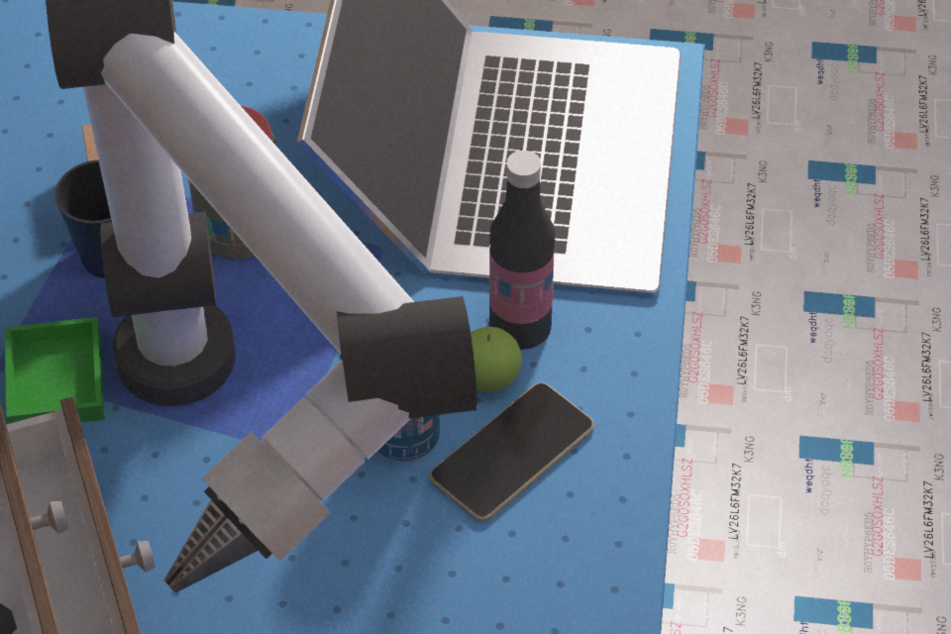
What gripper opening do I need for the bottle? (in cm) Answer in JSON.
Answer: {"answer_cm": 6}
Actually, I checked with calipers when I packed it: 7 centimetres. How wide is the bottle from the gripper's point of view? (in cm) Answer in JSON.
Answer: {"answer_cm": 7}
